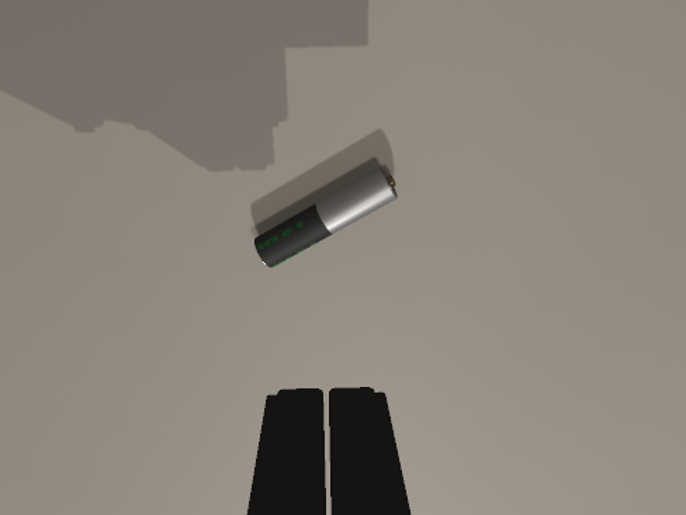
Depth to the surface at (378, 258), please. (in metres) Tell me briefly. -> Looks like 0.207 meters.
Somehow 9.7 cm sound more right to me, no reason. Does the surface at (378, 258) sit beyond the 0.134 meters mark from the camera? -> yes
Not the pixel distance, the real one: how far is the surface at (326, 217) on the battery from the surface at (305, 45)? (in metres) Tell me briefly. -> Somewhere around 0.047 meters.
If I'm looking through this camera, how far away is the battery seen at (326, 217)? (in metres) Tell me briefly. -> I'd say 0.188 meters.
